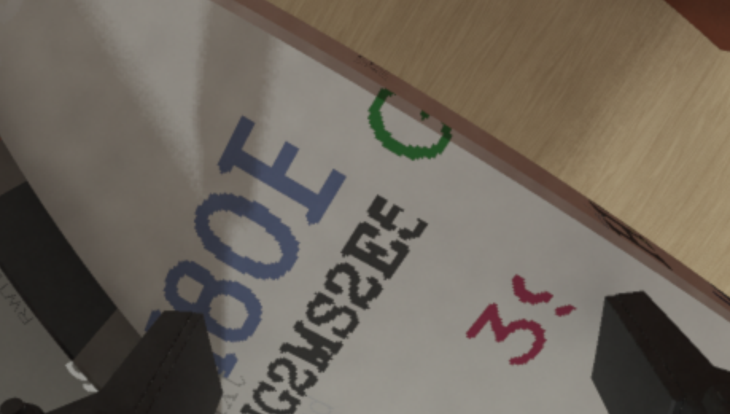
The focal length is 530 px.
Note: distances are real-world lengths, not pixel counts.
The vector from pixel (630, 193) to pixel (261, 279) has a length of 87.8 centimetres.
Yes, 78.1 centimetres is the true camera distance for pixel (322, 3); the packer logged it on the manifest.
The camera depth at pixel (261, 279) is 11.6 centimetres.
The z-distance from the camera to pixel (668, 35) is 74.5 centimetres.
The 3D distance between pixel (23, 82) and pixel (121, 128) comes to 3 centimetres.
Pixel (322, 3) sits 78.1 centimetres from the camera.
